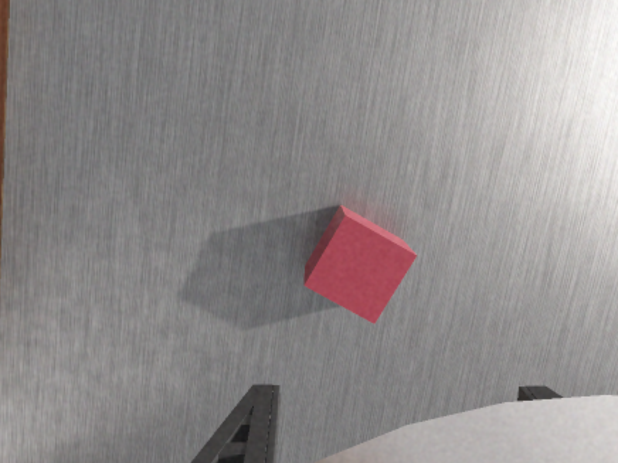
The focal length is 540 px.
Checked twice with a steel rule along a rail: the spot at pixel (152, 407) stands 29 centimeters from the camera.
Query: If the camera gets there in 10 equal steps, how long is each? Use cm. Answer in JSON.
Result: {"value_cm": 2.9}
